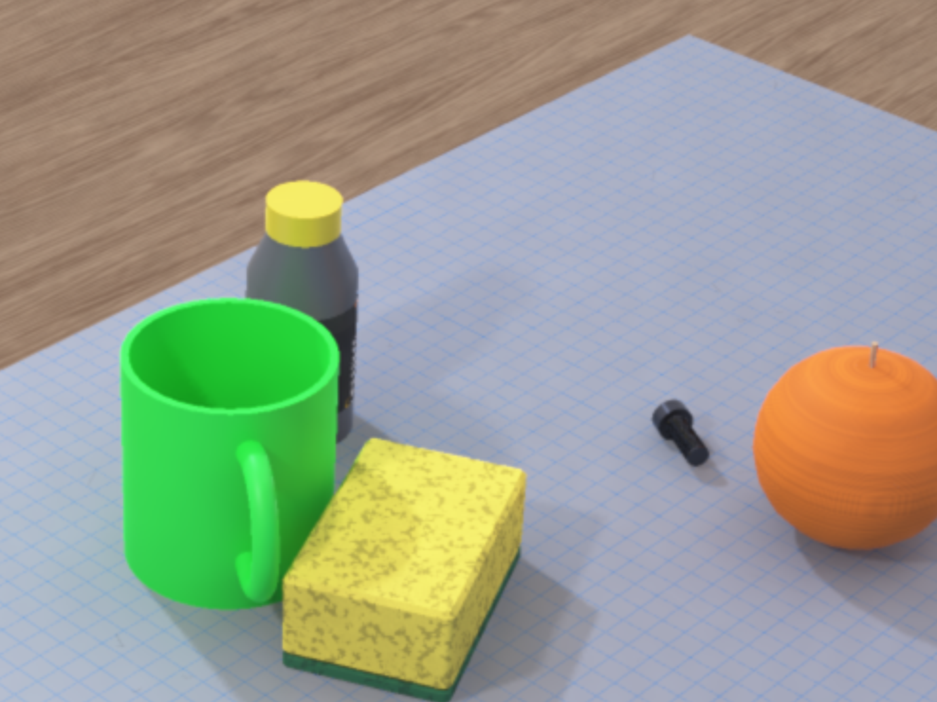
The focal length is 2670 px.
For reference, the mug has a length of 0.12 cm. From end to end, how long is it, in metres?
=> Roughly 0.118 m. The 0.12 cm figure must have the wrong number or unit.
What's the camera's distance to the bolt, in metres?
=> 1.089 m
